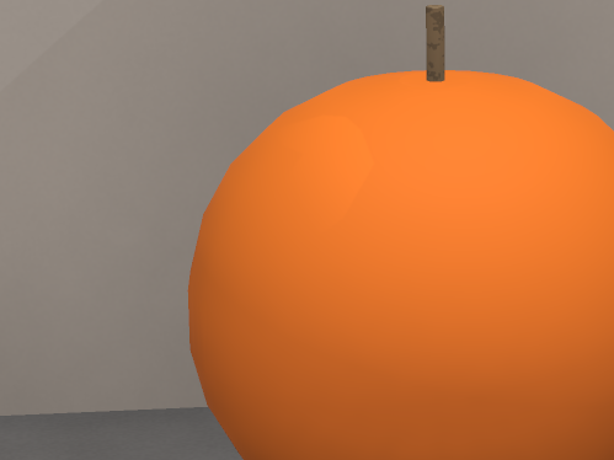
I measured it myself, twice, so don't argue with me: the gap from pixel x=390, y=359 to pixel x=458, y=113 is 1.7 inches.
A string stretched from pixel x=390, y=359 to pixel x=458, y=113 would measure 1.7 inches.
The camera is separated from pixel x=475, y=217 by 17.1 inches.
